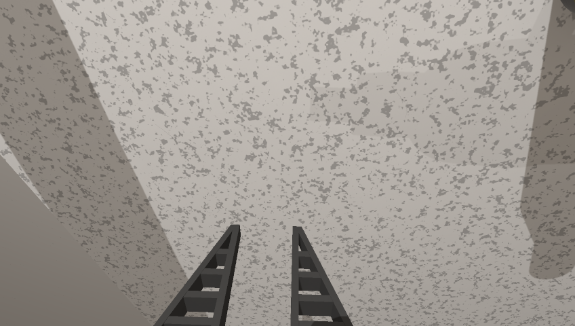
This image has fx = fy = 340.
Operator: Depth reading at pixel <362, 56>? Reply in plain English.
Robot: I'd say 20.9 cm.
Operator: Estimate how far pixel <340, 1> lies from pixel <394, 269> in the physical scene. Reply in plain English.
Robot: Estimated: 25.4 cm.
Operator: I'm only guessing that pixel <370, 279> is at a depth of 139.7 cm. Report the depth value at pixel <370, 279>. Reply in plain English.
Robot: It's roughly 34.9 cm from the lens.
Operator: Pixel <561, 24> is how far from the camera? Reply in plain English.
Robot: Looks like 19 cm.
